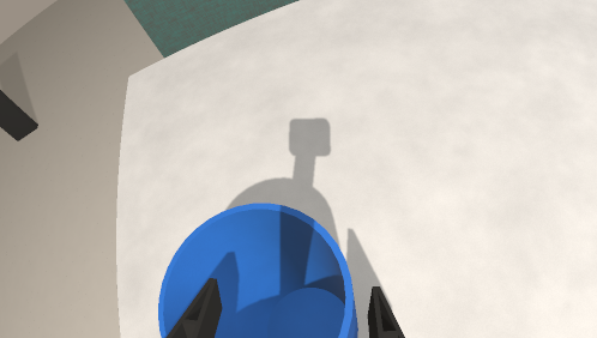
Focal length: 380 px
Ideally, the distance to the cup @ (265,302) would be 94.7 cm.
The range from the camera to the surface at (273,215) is 17 cm.
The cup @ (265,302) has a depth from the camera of 23.1 cm.
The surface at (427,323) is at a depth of 21 cm.
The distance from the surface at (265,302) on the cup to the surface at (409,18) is 29.4 cm.
